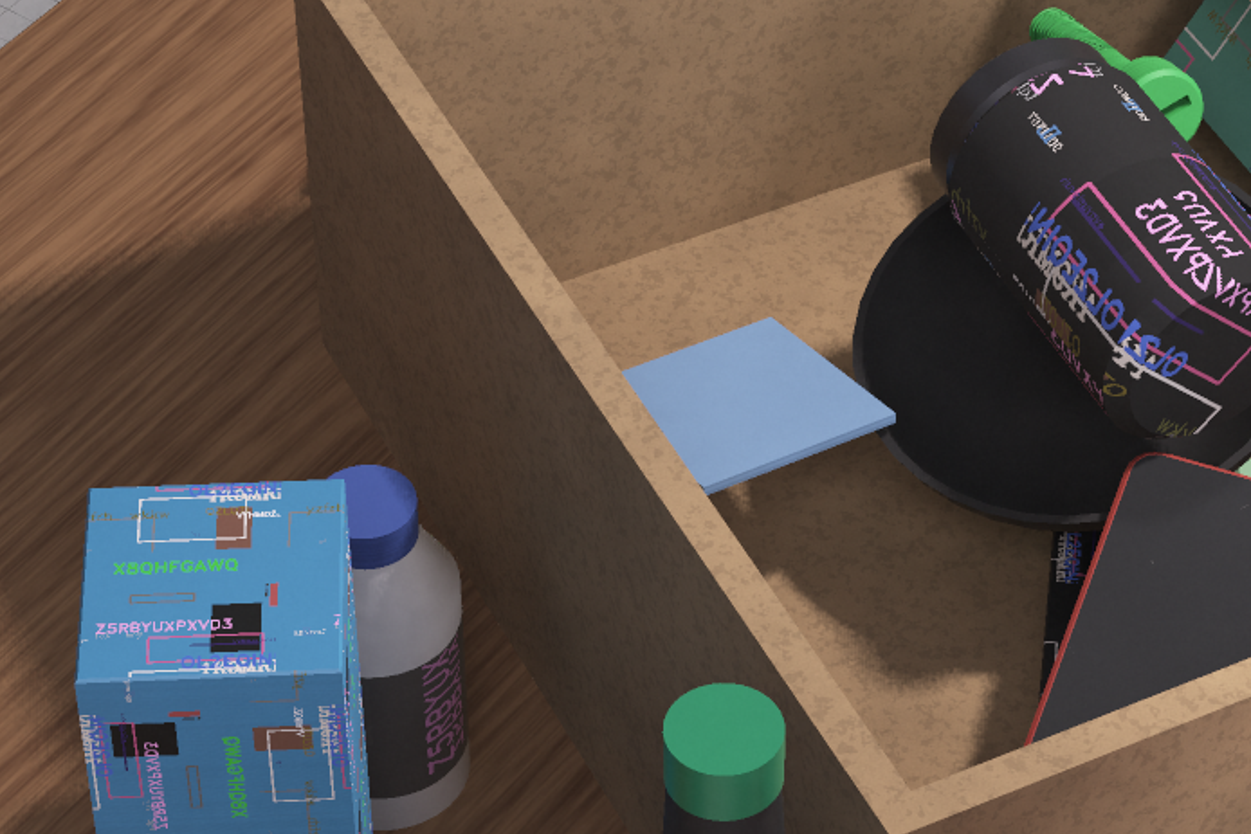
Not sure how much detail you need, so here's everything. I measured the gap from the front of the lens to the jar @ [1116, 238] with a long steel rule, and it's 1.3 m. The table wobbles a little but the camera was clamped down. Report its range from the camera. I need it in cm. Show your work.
Distance: about 130.0 cm (given)
No estimate is needed, so the answer is 130.0 cm.
